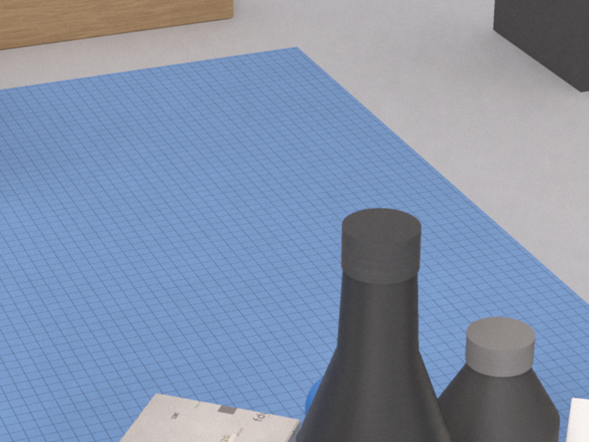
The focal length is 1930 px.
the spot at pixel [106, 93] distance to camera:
143.3cm
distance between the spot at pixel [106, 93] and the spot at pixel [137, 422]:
56.8cm
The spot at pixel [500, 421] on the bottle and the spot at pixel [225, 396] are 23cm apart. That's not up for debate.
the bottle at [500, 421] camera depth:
75.9cm
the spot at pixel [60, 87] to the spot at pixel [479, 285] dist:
38.3cm
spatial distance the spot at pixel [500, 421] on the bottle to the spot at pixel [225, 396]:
23cm
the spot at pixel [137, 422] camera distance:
82cm
